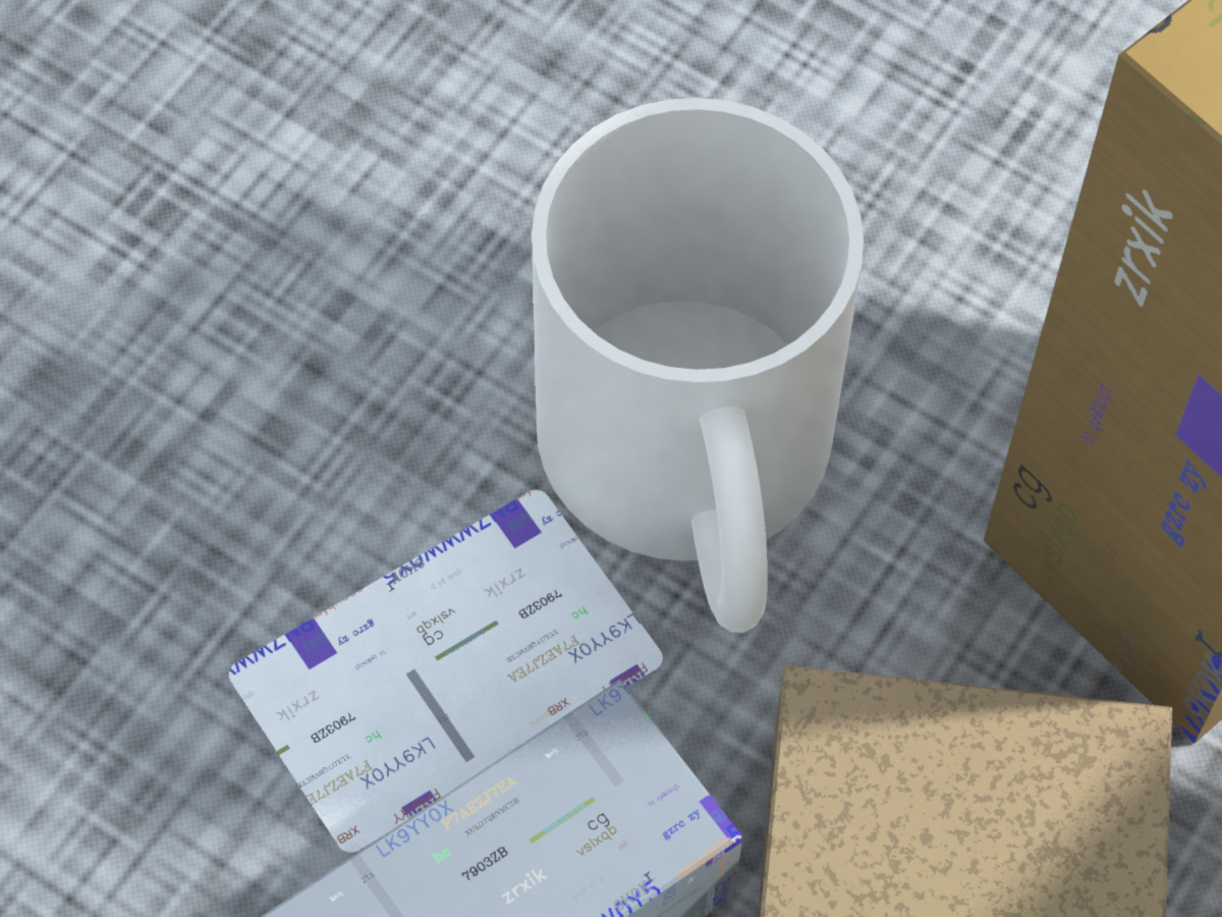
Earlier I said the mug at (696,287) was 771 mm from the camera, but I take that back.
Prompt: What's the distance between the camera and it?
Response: 721 mm

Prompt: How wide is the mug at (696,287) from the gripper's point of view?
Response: 69 mm

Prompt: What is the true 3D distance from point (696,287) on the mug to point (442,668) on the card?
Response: 112 mm

